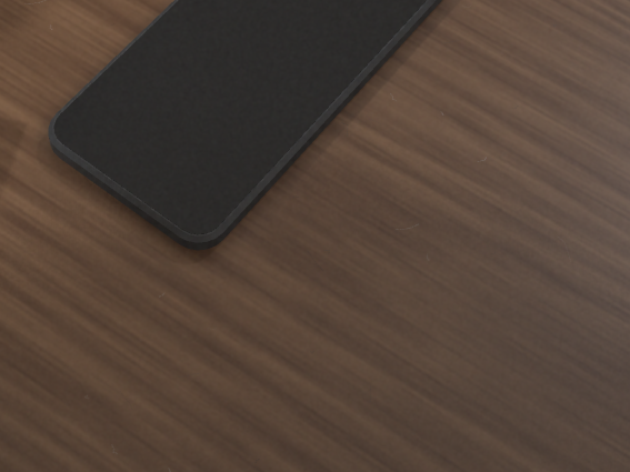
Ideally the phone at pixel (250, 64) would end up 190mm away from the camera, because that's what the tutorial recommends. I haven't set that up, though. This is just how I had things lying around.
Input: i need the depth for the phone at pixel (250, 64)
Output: about 468mm
